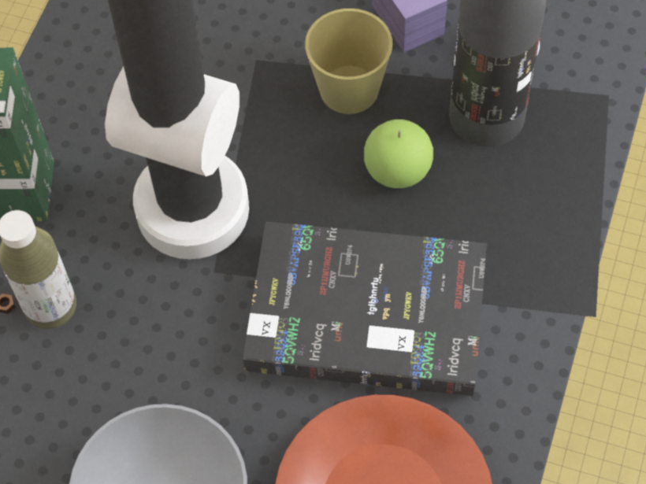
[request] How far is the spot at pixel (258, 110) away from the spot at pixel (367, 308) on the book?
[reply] About 0.26 m apart.
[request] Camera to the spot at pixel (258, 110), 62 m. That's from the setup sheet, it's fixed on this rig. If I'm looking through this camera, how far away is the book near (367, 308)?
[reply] Close to 1.31 m.
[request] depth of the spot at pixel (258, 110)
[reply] It looks closer to 1.45 m, so I'd double-check that 62 m.
